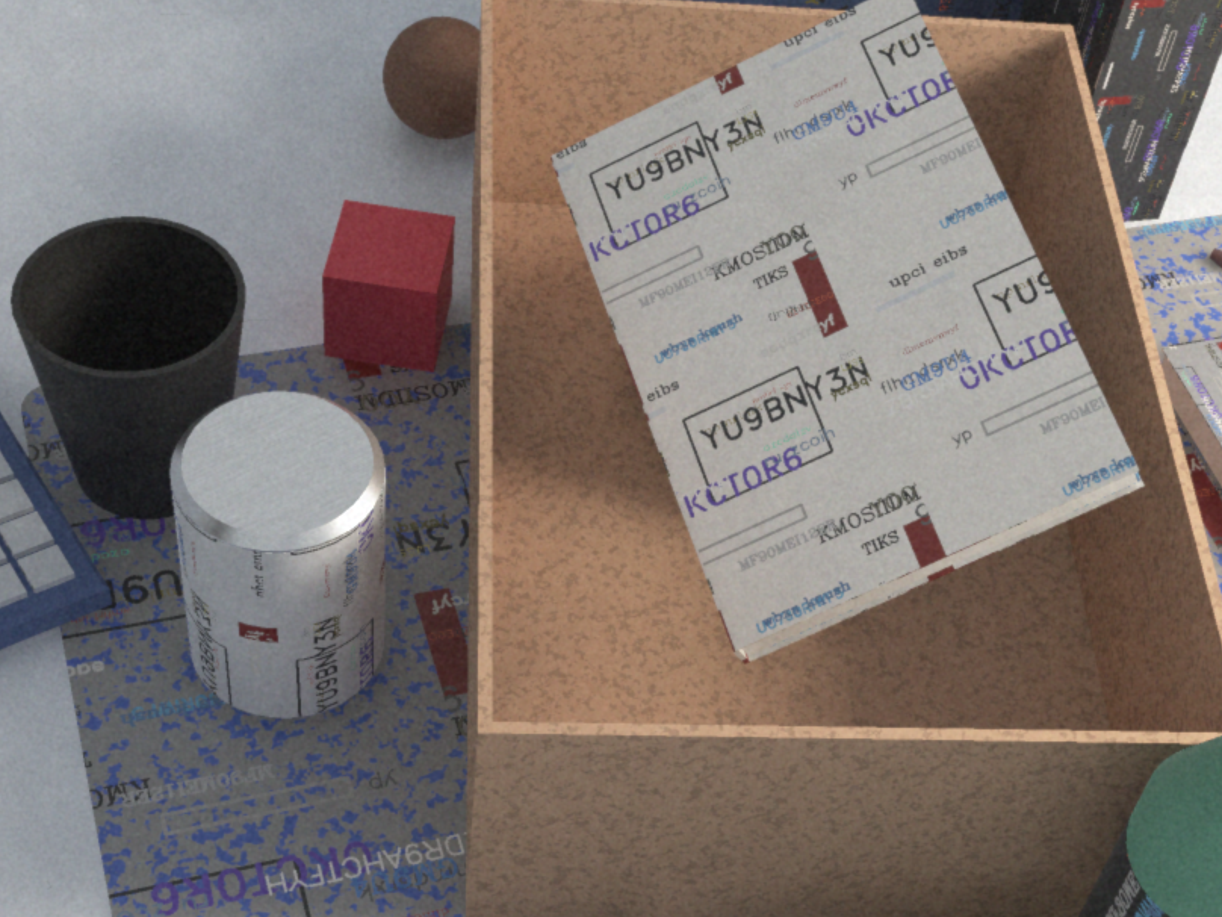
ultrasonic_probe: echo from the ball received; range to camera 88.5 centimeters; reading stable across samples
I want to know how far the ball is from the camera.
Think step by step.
Depth = 88.5 cm (given)
No estimate is needed, so the answer is 88.5 cm.
